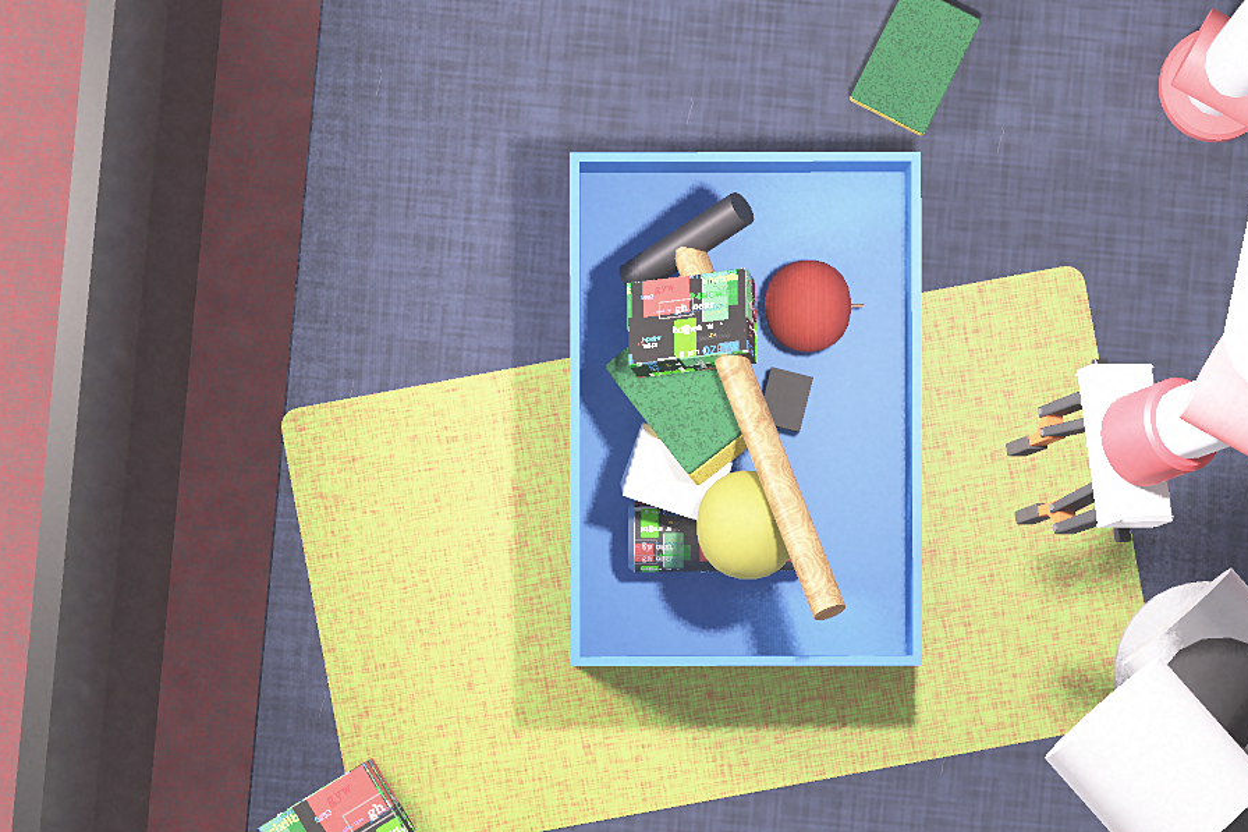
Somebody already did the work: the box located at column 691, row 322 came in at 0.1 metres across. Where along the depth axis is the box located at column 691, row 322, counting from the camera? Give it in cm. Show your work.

True span = 10.0 cm (given)
Edge pixels: (628, 331), (755, 315)
Span in the image = √((755 − 628)² + (331 − 315)²) = 128 px
Focal length ≈ 6490 px
Depth = focal length × true span / span in the image = 6490 × 10.0 / 128 = 507.0 cm
